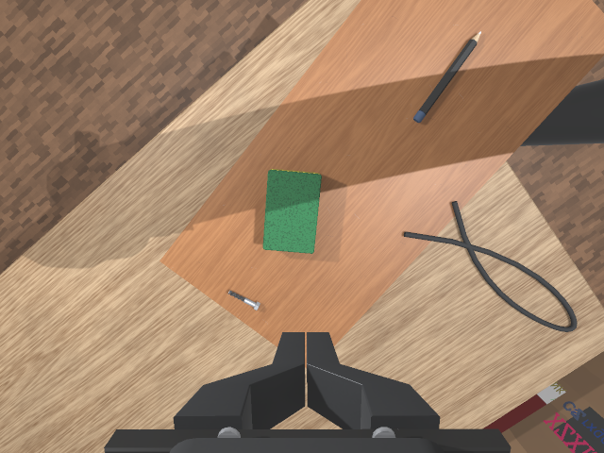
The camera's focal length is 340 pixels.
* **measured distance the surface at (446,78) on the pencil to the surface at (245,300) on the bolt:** 331 mm
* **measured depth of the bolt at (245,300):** 407 mm
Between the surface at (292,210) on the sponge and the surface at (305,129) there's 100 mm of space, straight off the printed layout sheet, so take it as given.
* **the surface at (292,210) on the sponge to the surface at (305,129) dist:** 100 mm
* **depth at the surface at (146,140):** 1109 mm
